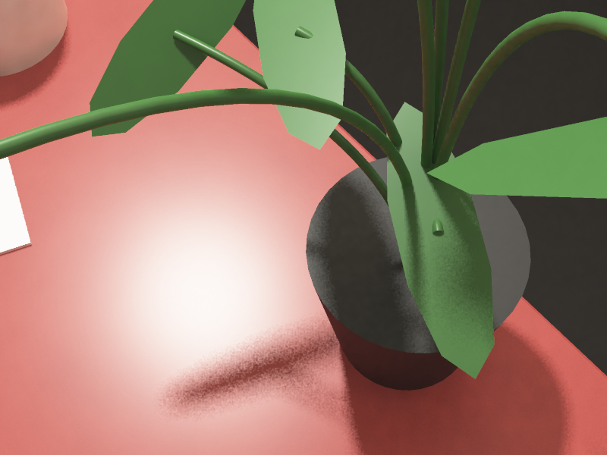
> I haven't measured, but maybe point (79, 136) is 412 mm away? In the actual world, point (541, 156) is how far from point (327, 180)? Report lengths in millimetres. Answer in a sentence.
My estimate is 345 mm.
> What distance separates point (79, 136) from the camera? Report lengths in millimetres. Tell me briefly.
Looks like 546 mm.
